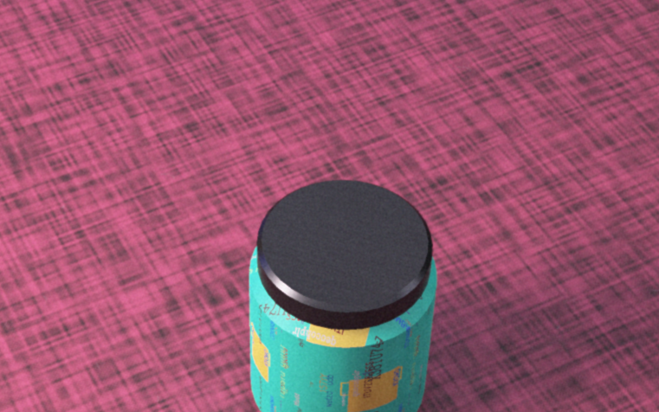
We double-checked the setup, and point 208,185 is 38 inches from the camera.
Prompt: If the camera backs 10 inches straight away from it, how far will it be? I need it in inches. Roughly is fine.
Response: 48 inches.

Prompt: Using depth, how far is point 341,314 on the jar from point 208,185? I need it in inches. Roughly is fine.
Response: 9 inches.

